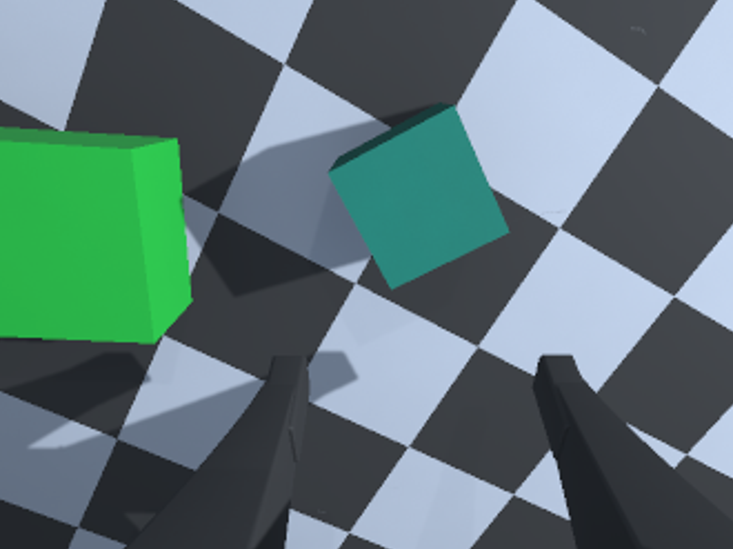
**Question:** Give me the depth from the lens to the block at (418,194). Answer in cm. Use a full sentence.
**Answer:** Along the camera's viewing axis, the block at (418,194) is 13.7 cm out.

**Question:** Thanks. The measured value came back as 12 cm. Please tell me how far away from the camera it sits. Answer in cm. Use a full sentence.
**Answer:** Relative to the camera, the block at (418,194) sits at a depth of 12 cm.

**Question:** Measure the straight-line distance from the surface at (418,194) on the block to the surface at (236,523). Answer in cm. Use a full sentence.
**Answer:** The straight-line distance between the surface at (418,194) on the block and the surface at (236,523) is 7.6 cm.

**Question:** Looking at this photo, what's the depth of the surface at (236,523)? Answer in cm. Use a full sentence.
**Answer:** The range from the camera to the surface at (236,523) is 8.3 cm.

